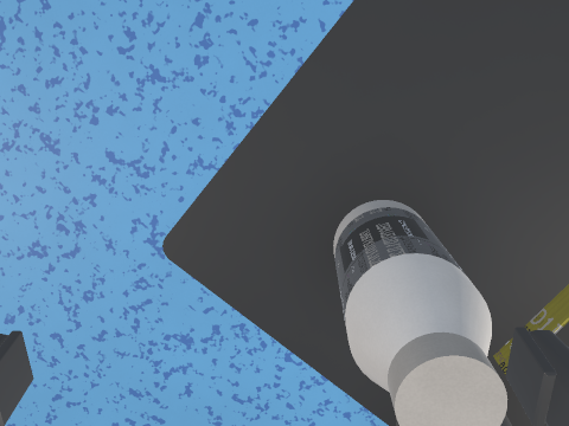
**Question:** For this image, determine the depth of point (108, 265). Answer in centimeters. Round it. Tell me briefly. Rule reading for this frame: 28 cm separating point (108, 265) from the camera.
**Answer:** Based on your figure, 28 cm.

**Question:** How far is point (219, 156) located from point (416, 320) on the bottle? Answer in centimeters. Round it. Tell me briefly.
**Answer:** It comes to 14 cm.

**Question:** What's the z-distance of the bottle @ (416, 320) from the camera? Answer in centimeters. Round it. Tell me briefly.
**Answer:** Depth: 16 cm.

